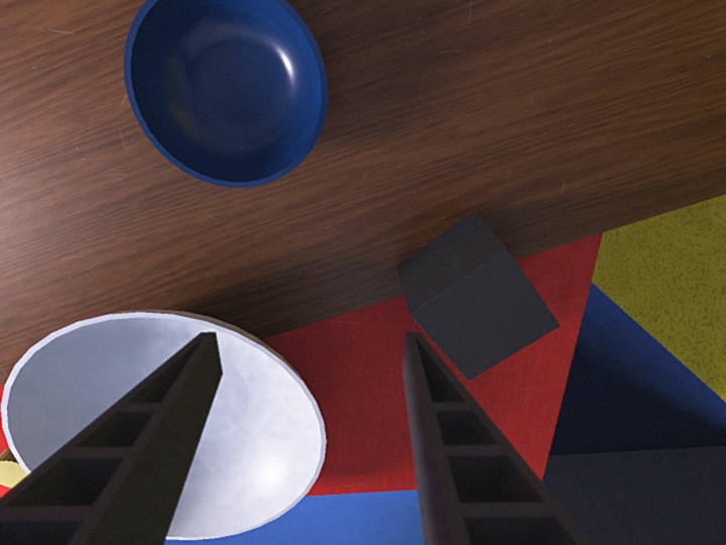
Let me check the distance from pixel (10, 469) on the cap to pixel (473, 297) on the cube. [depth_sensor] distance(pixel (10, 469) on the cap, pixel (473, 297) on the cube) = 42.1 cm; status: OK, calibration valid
42.1 cm.
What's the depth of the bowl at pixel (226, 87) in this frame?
25.9 cm.
